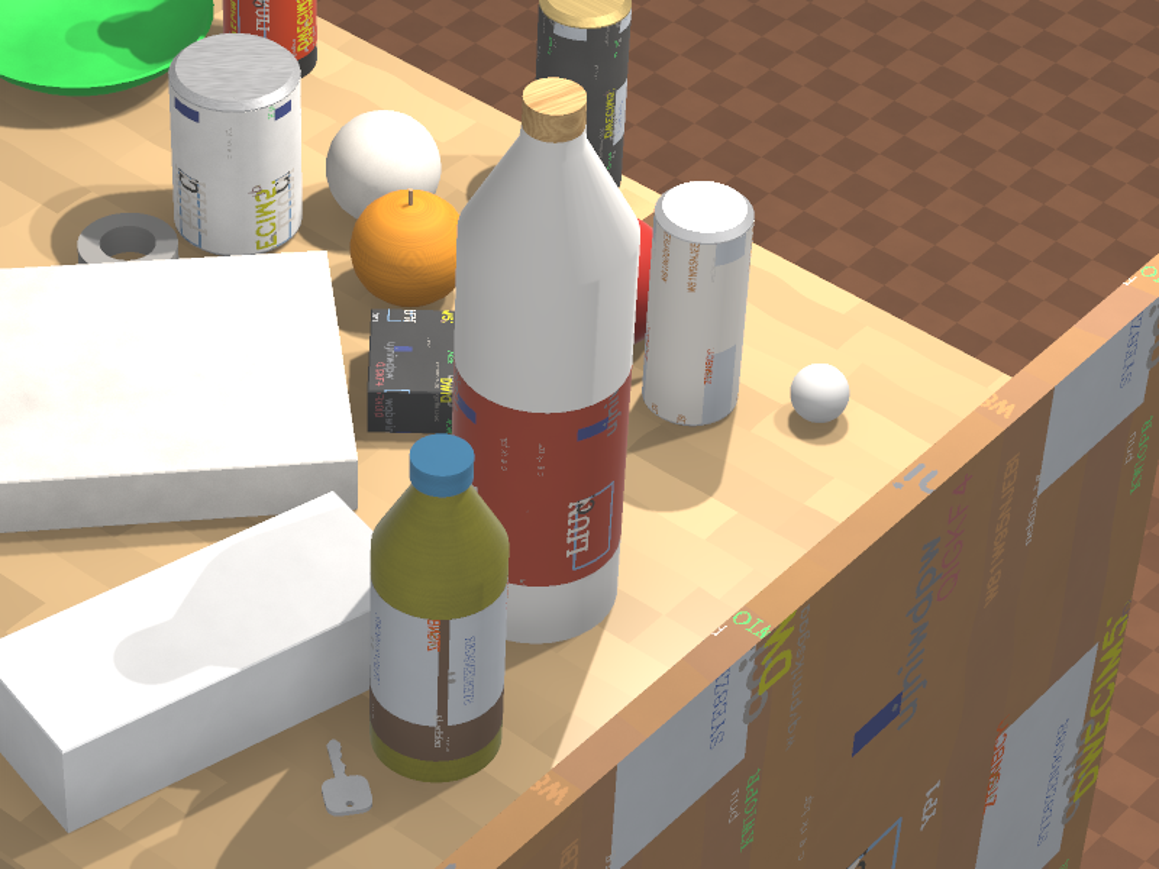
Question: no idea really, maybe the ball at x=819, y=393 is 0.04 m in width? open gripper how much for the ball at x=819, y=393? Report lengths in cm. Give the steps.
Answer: Distance ≈ 197.9 cm
Opposite edges: (790, 393), (848, 393)
Apparent size = 848 - 790 = 58 px
Focal length ≈ 3630 px
Physical size = distance * apparent size / focal length = 197.9 * 58 / 3630 = 3.2 cm
